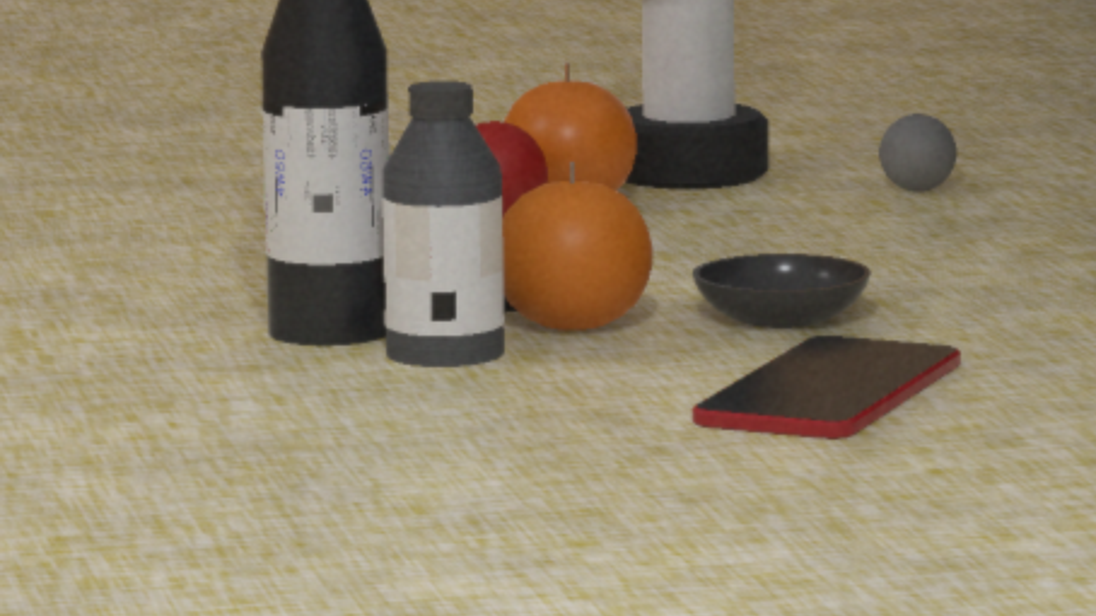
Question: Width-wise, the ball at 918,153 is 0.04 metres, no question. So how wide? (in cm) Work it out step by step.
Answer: Physical size ~ 4.0 cm, as given
No estimate is needed, so the answer is 4.0 cm.
